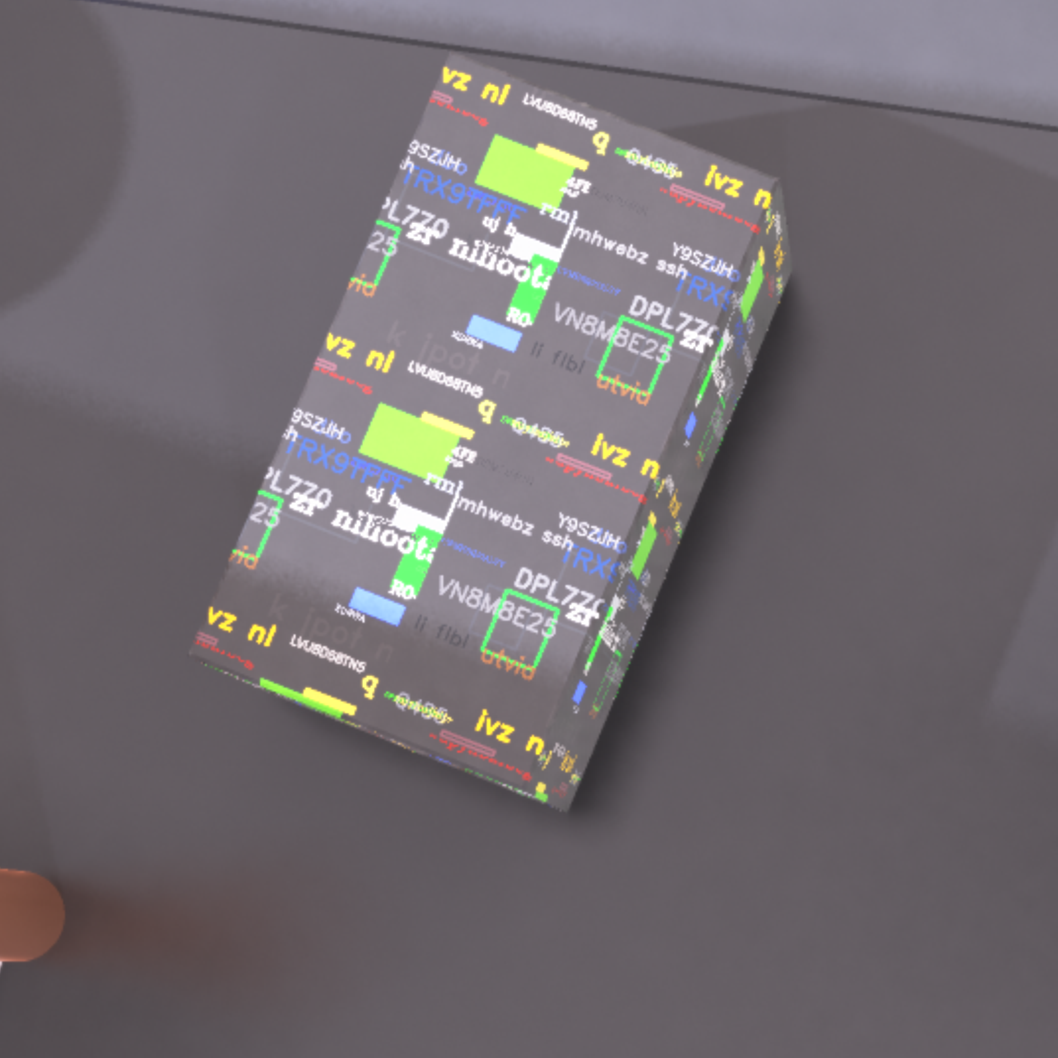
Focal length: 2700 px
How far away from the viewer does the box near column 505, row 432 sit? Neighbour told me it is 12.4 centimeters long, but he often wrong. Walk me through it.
True size ≈ 12.9 cm
Edges: (376, 735), (631, 122)
Size in the image = √((631 - 376)² + (735 - 122)²) = 664 px
Depth = focal length · true size / size in the image = 2700 · 12.9 / 664 = 52.5 cm
